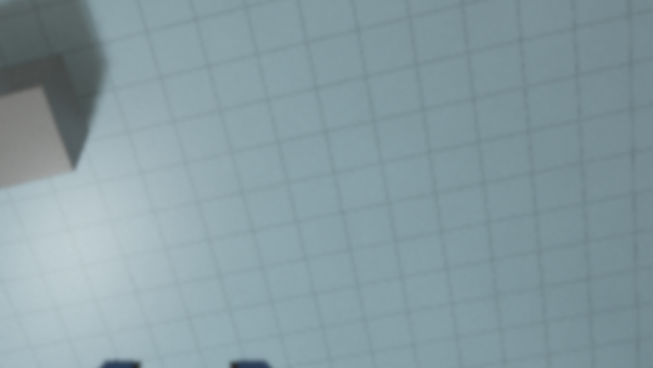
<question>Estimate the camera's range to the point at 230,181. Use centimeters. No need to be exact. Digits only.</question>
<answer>33</answer>
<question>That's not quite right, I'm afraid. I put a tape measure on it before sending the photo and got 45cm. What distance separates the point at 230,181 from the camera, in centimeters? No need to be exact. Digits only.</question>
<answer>45</answer>
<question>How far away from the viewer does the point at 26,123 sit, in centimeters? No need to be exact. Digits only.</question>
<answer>35</answer>
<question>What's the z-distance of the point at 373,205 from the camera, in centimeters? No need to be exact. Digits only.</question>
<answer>48</answer>
